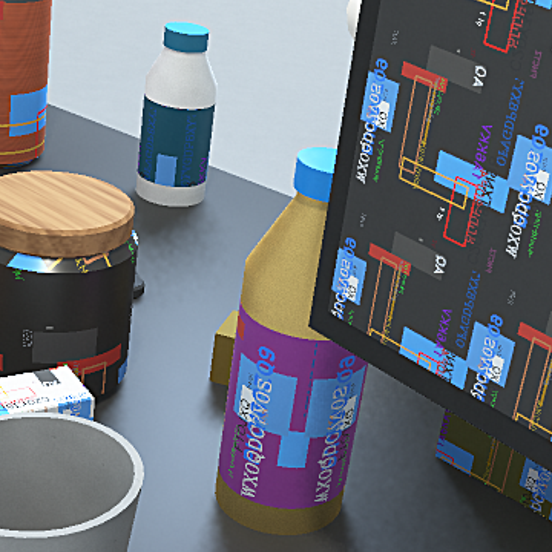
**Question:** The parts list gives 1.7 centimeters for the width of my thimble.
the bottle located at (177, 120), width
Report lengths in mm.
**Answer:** ~48 millimeters

